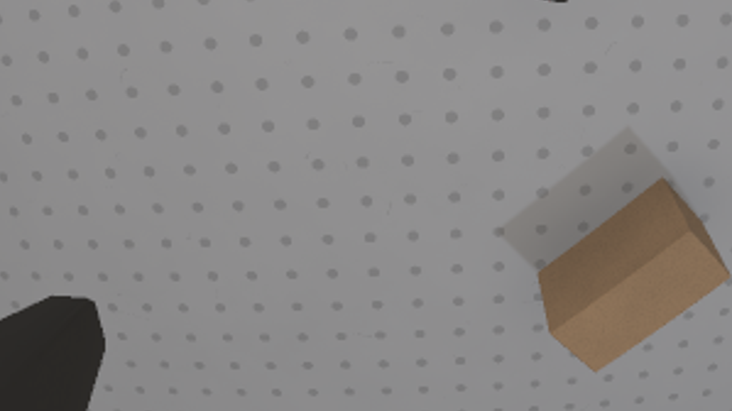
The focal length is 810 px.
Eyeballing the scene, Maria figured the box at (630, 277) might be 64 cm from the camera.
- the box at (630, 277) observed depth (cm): 39
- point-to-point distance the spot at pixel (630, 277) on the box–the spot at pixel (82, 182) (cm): 30
